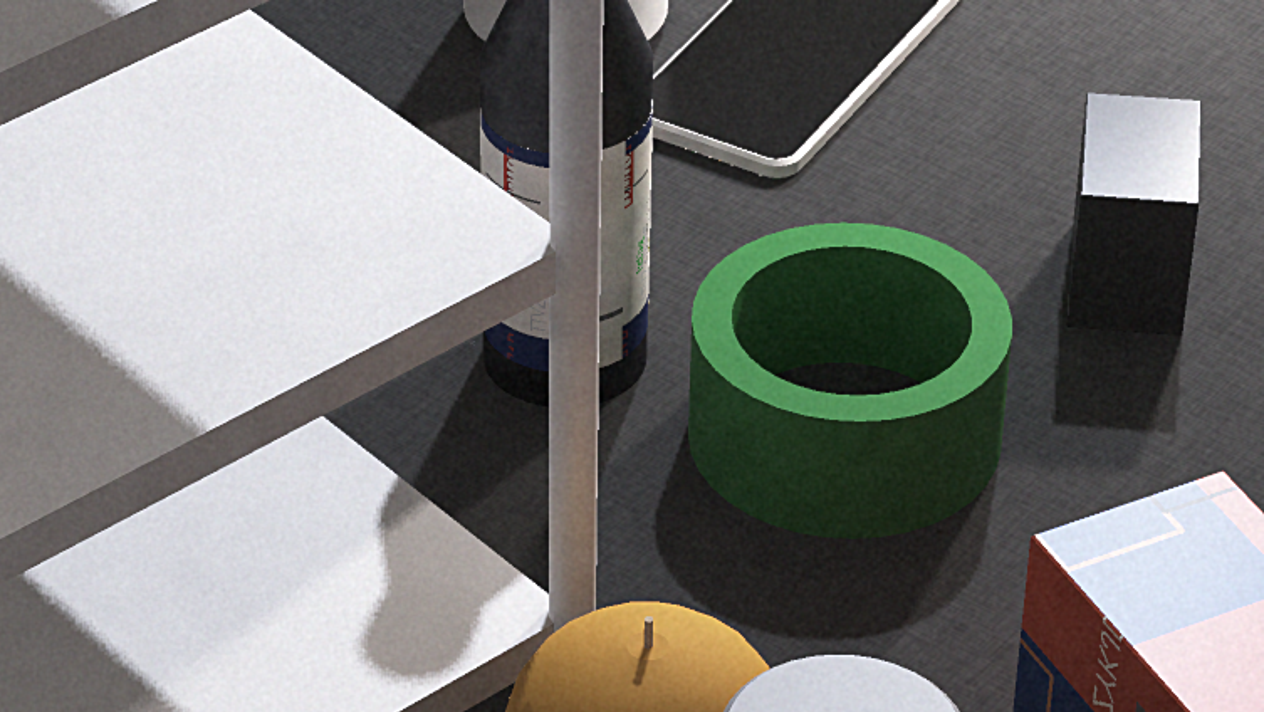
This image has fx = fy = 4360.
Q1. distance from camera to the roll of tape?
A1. 1.35 metres

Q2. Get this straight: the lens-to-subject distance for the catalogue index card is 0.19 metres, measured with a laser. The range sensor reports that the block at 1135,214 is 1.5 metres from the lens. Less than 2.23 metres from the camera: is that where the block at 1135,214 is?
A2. yes

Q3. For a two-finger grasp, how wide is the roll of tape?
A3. 0.1 metres

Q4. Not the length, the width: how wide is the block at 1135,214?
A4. 0.04 metres

